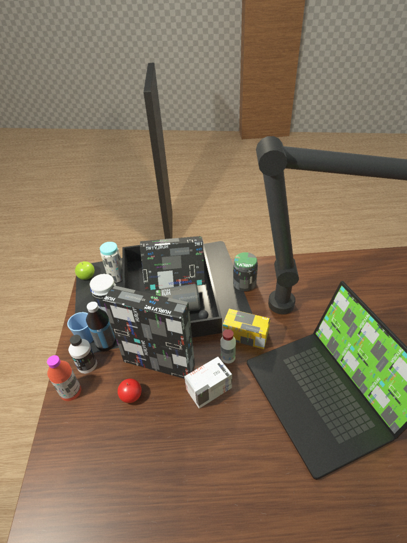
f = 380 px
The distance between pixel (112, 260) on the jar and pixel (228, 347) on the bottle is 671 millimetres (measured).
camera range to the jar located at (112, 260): 1711 millimetres
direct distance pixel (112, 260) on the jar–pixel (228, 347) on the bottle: 671 millimetres
